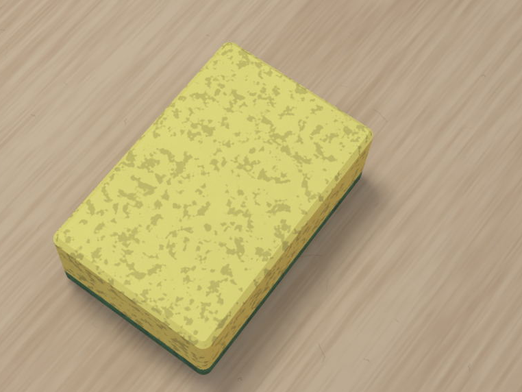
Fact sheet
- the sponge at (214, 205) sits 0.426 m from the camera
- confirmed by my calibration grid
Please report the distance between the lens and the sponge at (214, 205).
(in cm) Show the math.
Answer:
Depth = 42.6 cm (as stated)
So the depth is 42.6 cm.
